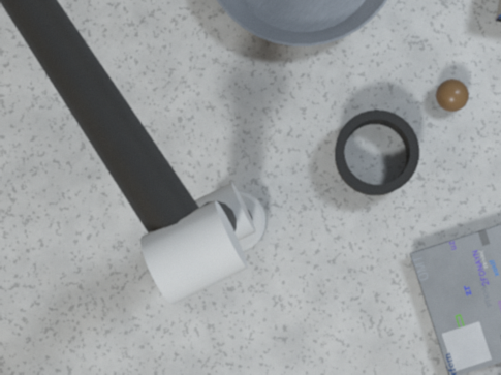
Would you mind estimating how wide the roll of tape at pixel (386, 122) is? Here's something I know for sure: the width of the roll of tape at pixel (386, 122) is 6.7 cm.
6.7 cm

